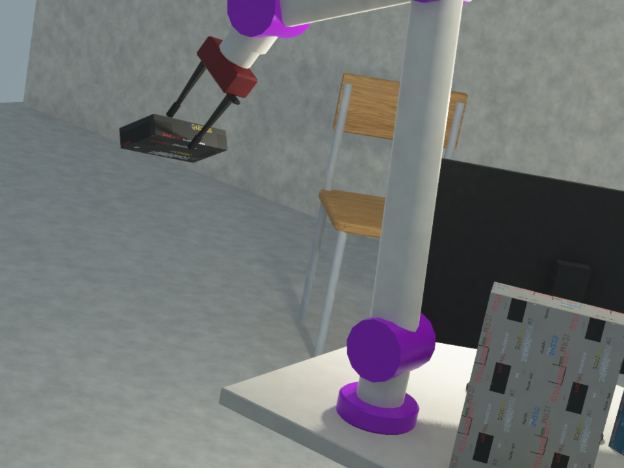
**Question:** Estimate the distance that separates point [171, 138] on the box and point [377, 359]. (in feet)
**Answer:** 1.7 feet

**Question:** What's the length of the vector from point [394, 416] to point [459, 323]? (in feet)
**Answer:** 0.8 feet

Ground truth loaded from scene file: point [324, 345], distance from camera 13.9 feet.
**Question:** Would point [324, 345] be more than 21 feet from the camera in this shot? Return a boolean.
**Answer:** False

